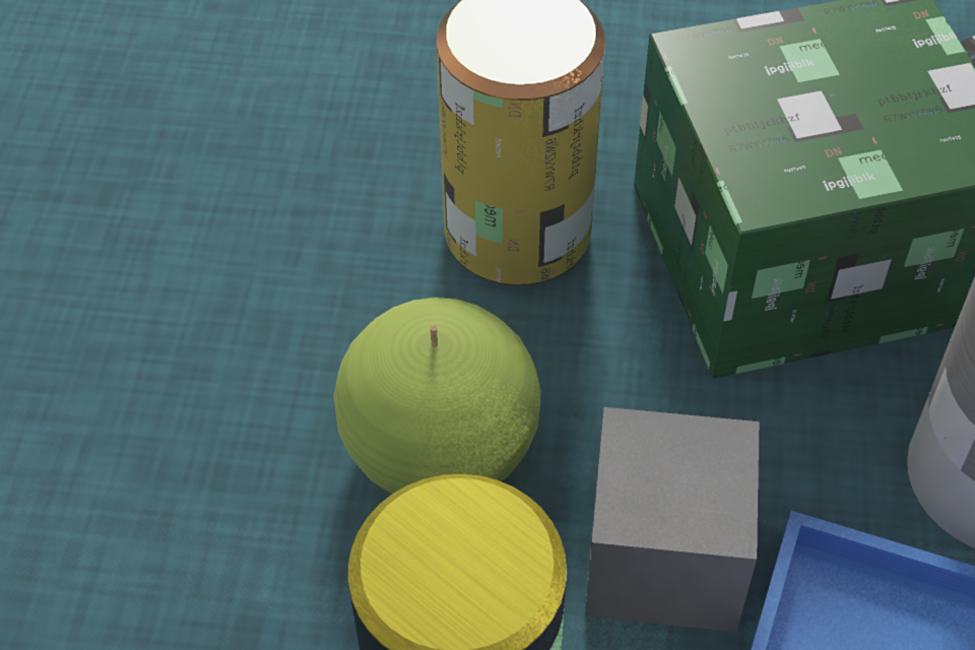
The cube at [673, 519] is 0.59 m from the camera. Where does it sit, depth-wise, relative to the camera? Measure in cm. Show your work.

Distance = 59.0 cm (your figure)
There's nothing to calculate: the depth is 59.0 cm.
